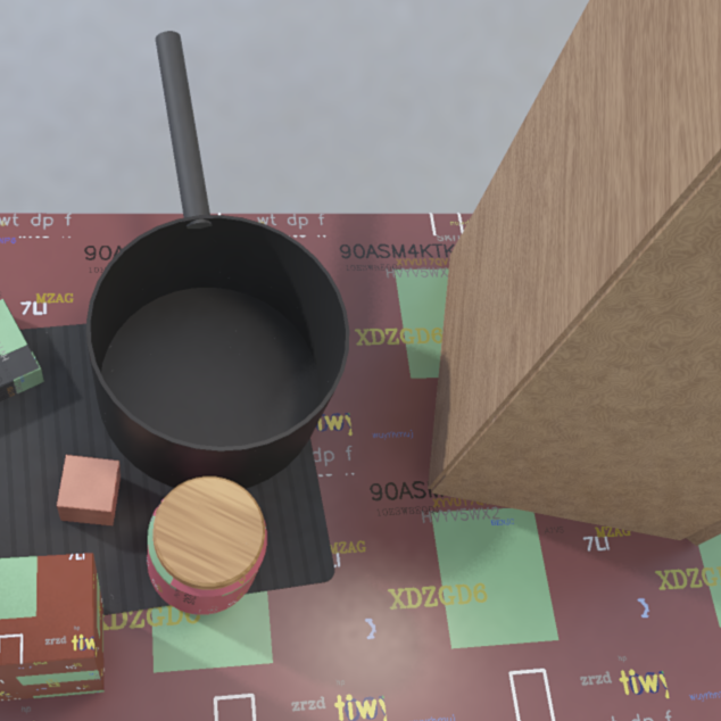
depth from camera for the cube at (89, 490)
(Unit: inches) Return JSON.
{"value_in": 29.7}

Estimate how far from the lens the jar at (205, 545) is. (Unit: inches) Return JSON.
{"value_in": 27.5}

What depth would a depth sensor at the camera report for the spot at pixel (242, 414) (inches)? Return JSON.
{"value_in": 33.2}

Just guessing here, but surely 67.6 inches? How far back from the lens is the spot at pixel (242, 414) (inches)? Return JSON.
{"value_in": 33.2}

